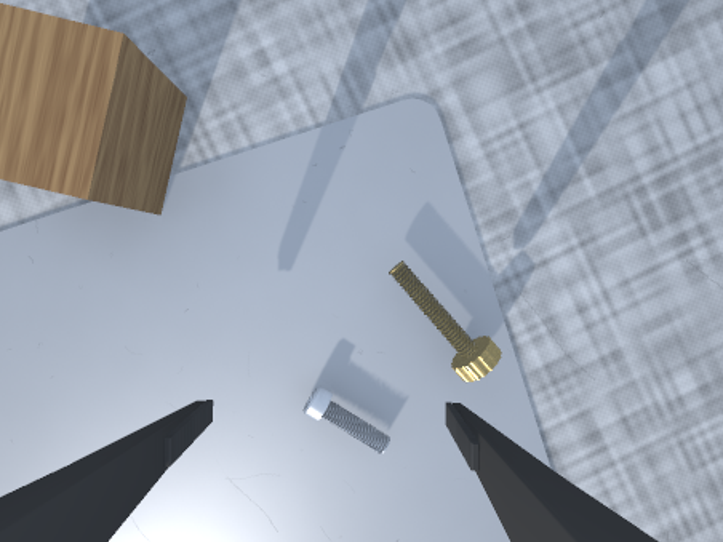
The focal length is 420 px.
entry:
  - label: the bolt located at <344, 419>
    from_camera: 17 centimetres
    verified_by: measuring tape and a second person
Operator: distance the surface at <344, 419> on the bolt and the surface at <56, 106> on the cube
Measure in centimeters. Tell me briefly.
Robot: I get 14.6 cm.
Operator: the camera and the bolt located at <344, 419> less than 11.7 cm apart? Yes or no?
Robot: No
